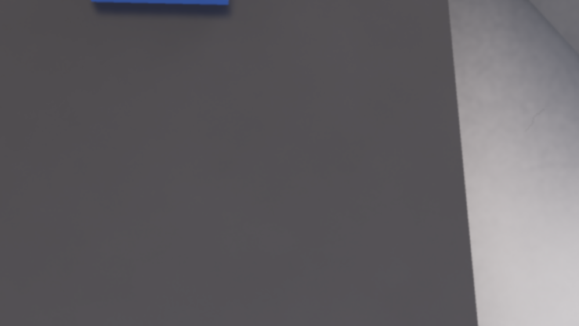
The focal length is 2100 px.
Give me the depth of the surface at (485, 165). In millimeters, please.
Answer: Estimated at 1036 mm.
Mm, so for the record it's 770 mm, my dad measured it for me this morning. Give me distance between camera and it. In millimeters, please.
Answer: The depth is 770 mm.
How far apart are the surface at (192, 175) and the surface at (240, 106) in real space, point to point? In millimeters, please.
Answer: 24 mm
